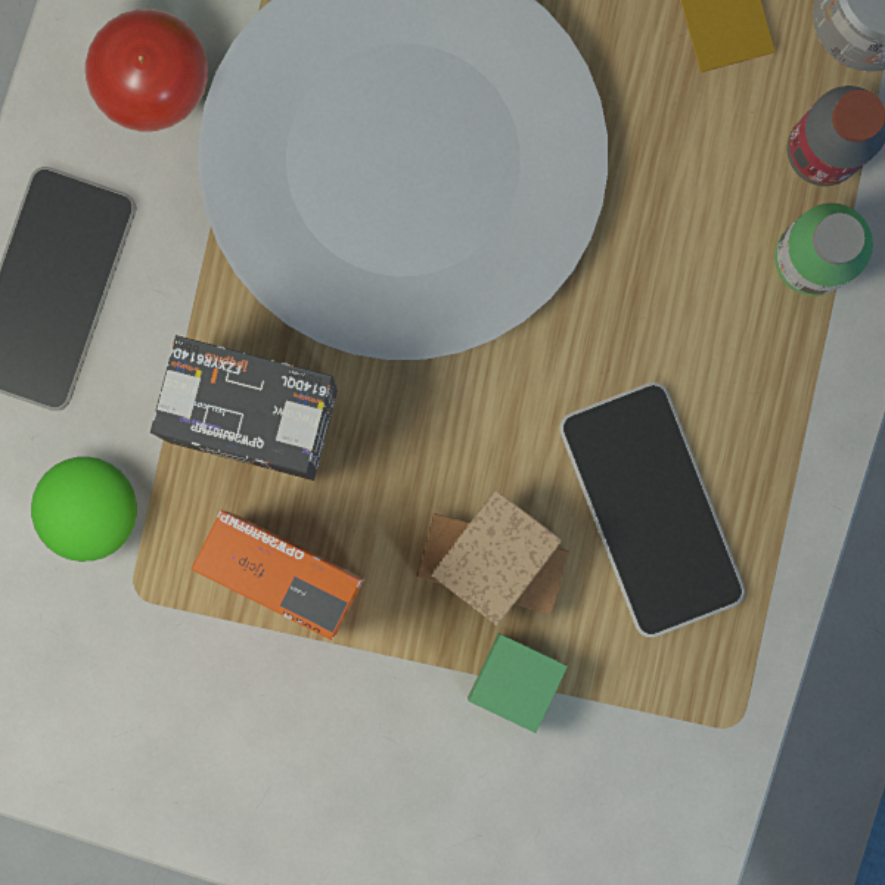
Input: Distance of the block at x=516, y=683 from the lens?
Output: Approx. 1.87 m
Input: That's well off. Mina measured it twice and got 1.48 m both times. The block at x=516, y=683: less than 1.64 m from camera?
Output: Yes
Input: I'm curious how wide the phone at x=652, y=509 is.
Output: Approx. 0.06 m
